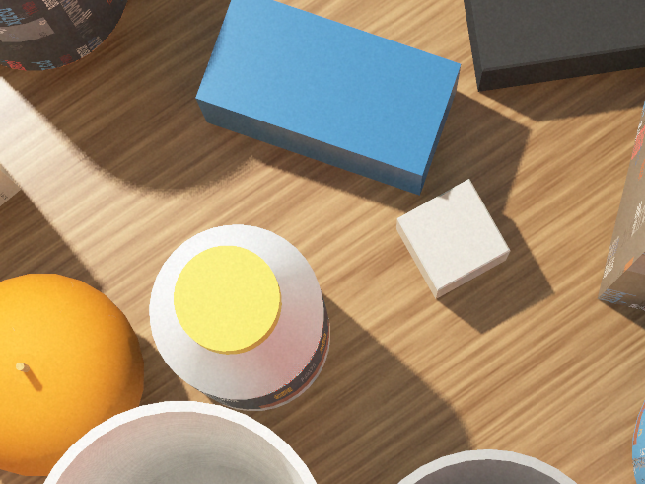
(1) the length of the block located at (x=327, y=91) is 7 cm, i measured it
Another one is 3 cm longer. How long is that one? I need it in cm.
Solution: 10 cm
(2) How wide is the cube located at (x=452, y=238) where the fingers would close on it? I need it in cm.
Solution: 2.6 cm
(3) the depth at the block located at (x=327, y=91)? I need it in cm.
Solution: 58.9 cm
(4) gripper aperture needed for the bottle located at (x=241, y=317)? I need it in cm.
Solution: 4.5 cm
